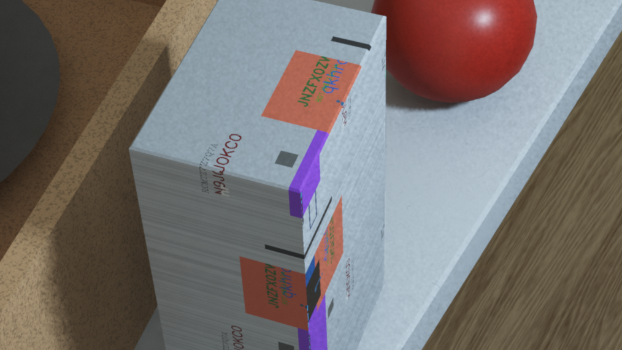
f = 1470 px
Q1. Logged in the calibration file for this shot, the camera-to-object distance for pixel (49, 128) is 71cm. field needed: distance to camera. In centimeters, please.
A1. It's 71cm.

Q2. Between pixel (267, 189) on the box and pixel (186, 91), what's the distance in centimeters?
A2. It comes to 5cm.

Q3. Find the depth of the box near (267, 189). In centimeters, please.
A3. 48cm from the camera.

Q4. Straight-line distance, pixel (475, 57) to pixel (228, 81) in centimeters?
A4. It comes to 19cm.

